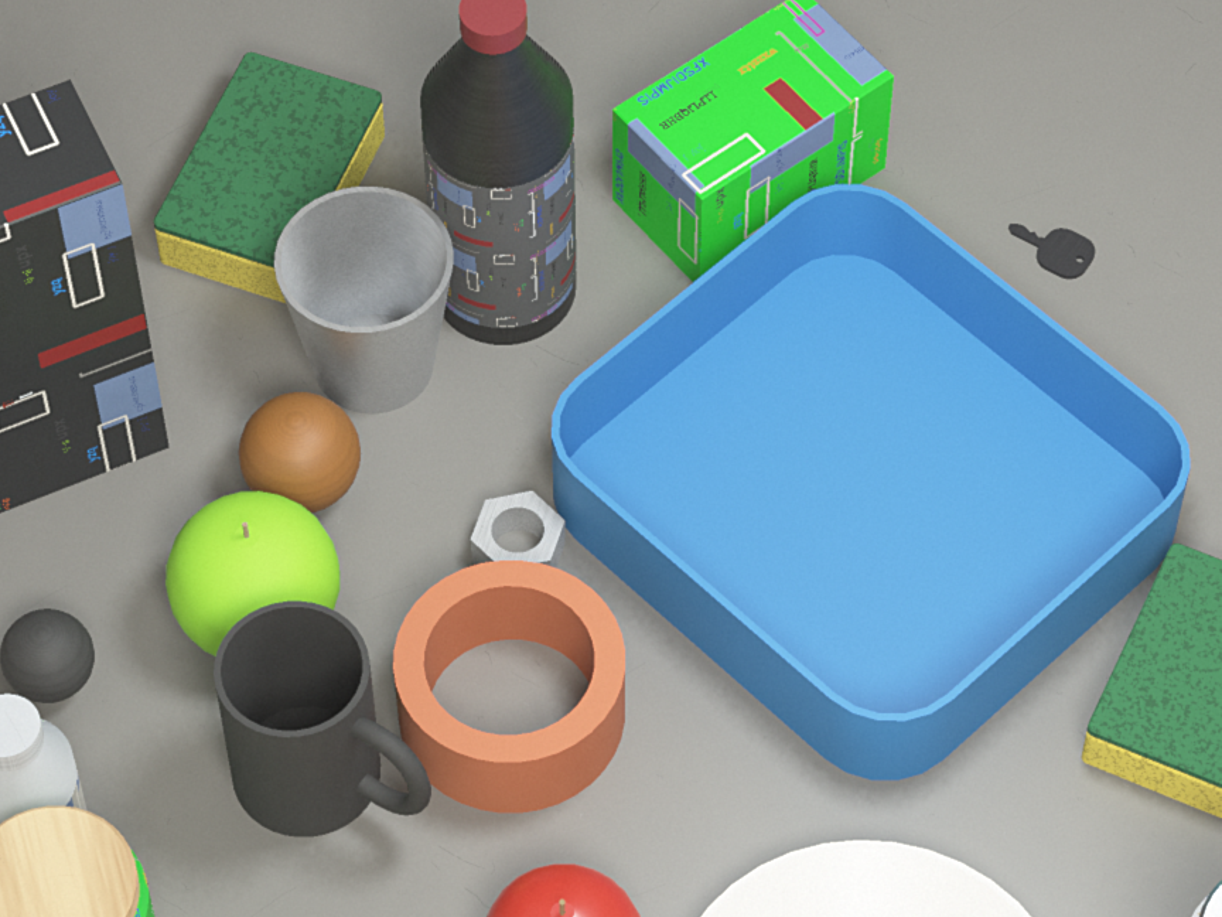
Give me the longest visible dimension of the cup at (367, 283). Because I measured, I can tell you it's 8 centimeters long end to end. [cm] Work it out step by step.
Physical size = 8.0 cm (given)
There's nothing to calculate: the length is 8.0 cm.
